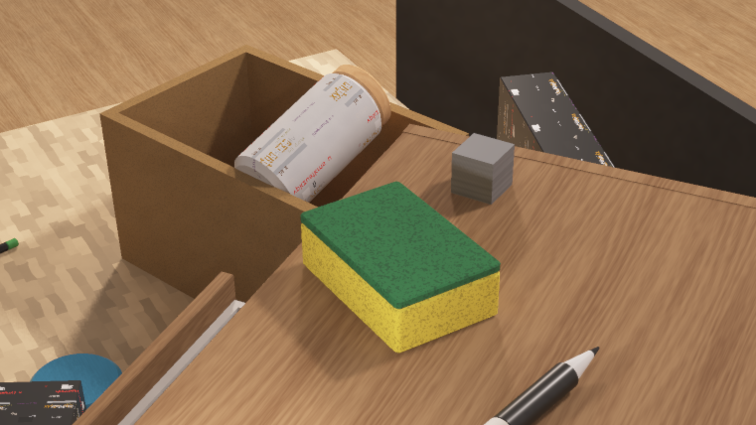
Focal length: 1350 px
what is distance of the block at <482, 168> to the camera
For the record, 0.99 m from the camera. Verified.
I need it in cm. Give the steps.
Distance from the camera = 99.0 cm (your figure)
So the depth is 99.0 cm.
